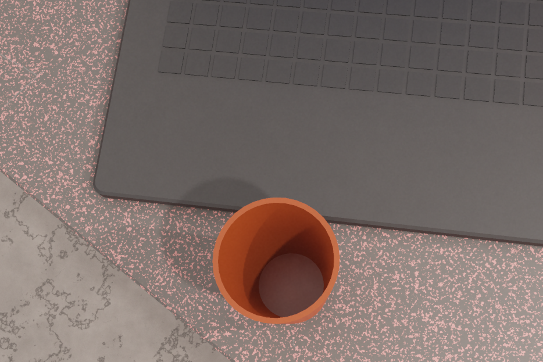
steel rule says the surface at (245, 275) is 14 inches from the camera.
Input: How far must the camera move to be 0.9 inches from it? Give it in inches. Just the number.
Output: 13.1
